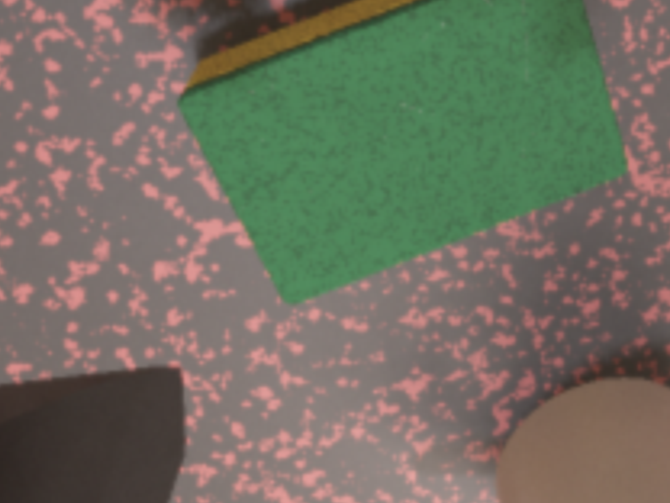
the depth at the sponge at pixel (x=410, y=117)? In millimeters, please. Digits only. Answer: 187
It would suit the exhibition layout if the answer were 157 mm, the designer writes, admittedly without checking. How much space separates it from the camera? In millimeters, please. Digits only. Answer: 187
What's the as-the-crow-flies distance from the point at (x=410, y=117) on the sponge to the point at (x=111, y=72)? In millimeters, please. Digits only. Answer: 87
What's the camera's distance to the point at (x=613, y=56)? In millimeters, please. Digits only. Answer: 209
